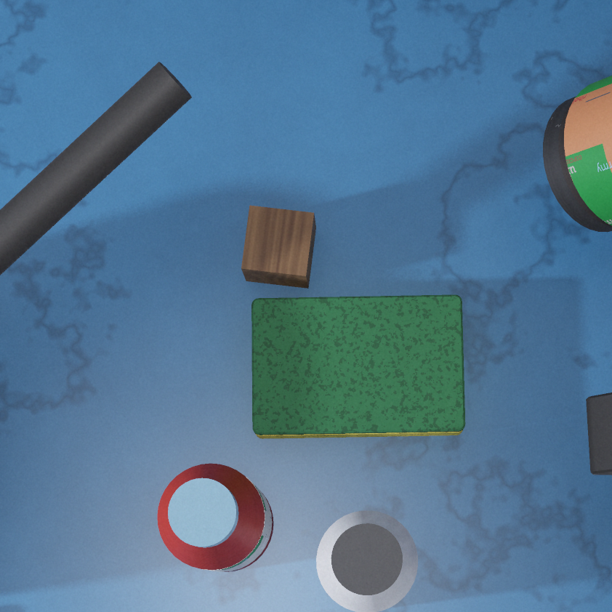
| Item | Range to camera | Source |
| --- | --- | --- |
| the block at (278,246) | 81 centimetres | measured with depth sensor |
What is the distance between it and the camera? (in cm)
81

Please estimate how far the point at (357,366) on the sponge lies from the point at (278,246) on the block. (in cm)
7.2

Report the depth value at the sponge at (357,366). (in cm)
80.8

